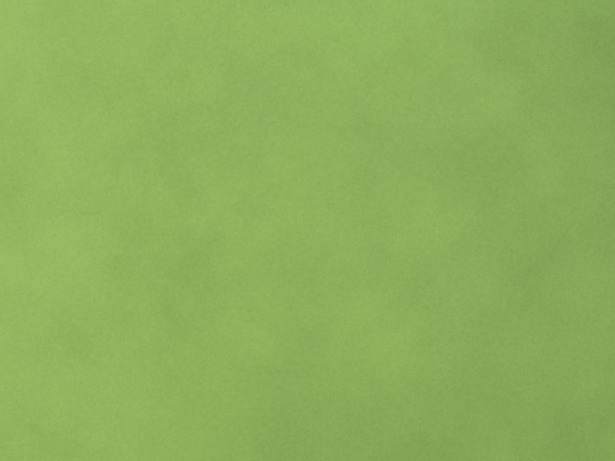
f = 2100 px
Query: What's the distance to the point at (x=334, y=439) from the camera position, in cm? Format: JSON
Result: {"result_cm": 53}
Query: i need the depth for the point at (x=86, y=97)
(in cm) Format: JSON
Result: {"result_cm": 50}
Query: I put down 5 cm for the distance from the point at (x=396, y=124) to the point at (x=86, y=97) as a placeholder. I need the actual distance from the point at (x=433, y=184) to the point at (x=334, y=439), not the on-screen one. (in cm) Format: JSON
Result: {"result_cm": 7}
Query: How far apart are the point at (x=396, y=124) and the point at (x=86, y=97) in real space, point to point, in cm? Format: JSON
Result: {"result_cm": 8}
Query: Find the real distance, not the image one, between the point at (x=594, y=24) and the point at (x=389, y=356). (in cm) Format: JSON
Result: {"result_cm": 10}
